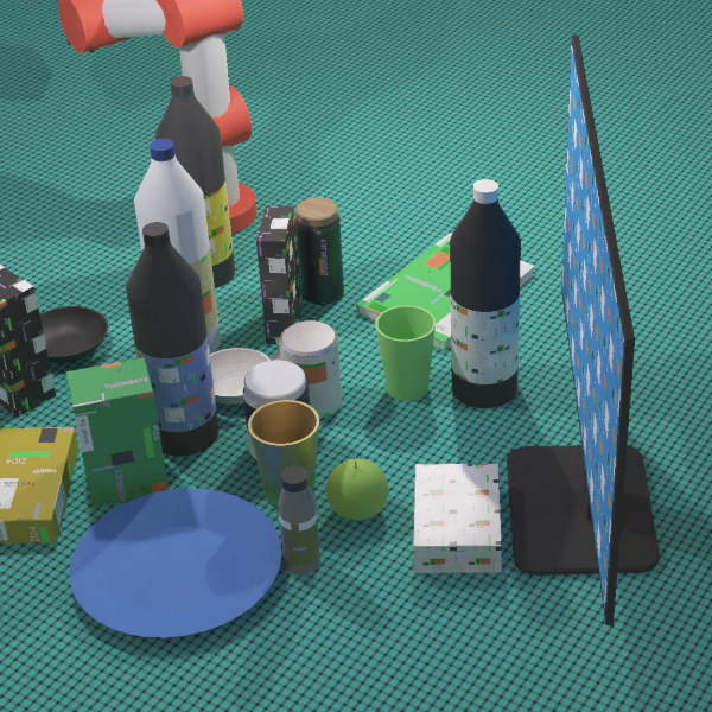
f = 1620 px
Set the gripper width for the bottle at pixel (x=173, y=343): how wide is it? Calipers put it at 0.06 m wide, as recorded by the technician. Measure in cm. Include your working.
Real size = 6.0 cm (as stated)
So the width is 6.0 cm.
